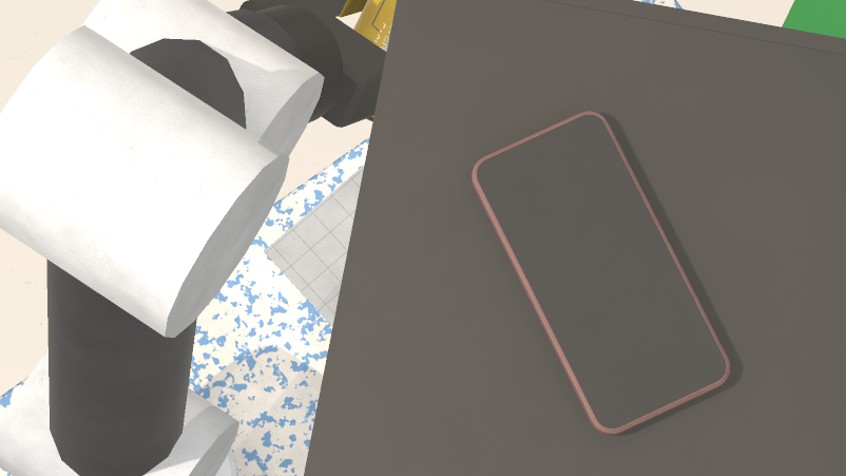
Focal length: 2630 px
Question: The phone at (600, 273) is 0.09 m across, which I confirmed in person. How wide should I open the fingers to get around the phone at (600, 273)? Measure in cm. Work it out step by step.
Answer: Real span ≈ 9.0 cm (from the question)
No estimate is needed, so the answer is 9.0 cm.
